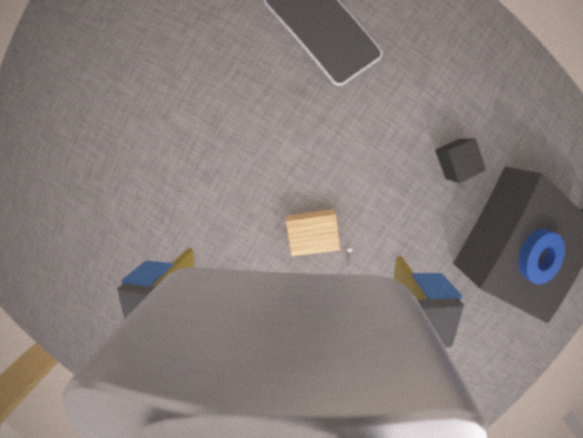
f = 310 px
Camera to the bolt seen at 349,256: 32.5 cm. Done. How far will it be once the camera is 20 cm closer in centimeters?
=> 12.5 cm
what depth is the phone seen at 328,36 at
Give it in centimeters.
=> roughly 26.7 cm
